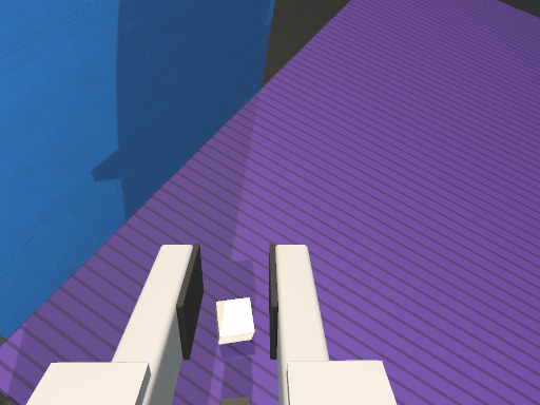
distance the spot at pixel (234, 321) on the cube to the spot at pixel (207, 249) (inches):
4
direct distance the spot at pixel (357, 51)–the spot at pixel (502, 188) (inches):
14
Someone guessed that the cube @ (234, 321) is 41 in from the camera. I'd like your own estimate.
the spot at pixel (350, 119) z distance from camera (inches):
24
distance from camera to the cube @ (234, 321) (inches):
15
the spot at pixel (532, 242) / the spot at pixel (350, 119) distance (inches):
13
